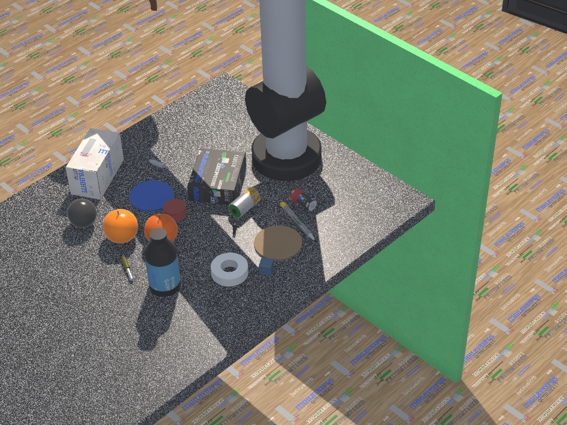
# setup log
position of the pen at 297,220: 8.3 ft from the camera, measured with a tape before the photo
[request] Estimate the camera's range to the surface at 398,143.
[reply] 9.4 ft
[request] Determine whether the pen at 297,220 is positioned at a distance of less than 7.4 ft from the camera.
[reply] no
